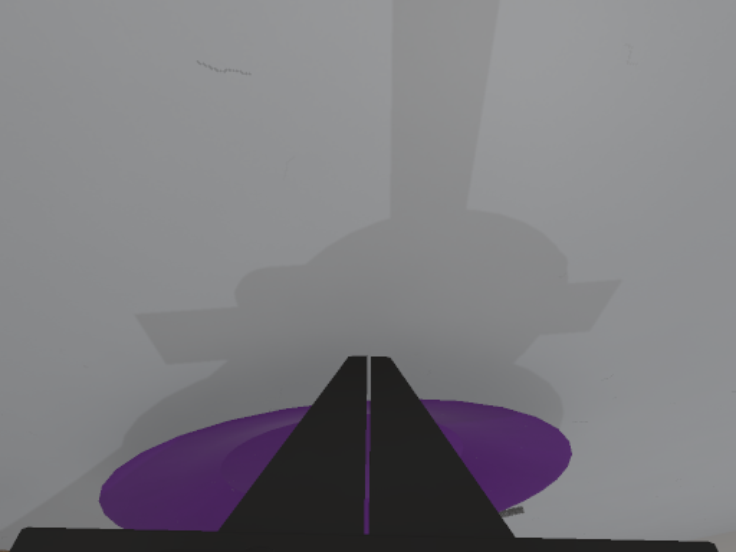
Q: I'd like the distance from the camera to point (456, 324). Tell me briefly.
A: 13.4 centimeters or so.
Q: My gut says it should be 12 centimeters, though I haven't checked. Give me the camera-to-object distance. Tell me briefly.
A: Point (456, 324) sits about 13.4 centimeters away.
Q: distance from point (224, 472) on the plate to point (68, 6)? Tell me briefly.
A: ~18.2 centimeters
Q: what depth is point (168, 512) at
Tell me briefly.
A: 19.7 centimeters.
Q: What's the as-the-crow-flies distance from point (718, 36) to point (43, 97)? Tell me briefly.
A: Around 11.4 centimeters, point to point.
